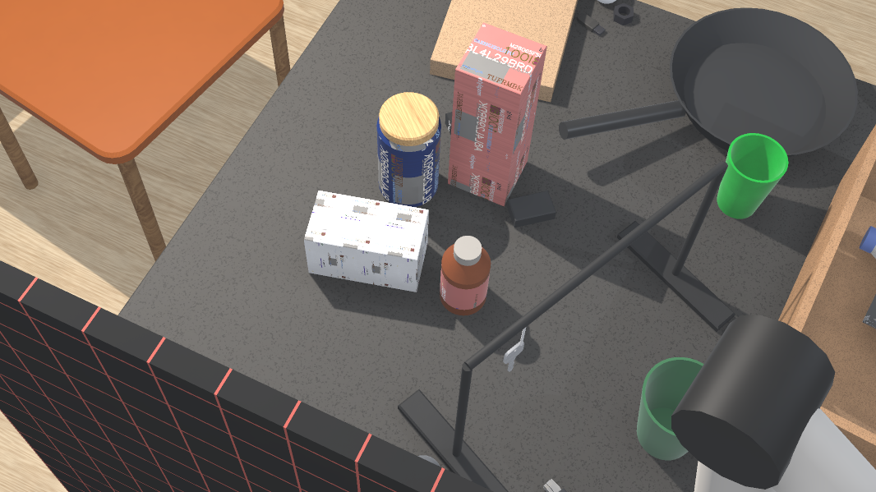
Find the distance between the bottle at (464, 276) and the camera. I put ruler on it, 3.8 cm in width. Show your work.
True size ≈ 3.8 cm (as stated)
Endpoints: (440, 273), (488, 277)
Apparent size = sqrt((488 - 440)^2 + (277 - 273)^2) = 48 px
Focal length ≈ 1090 px
Depth = focal length * true size / apparent size = 1090 * 3.8 / 48 = 86.3 cm
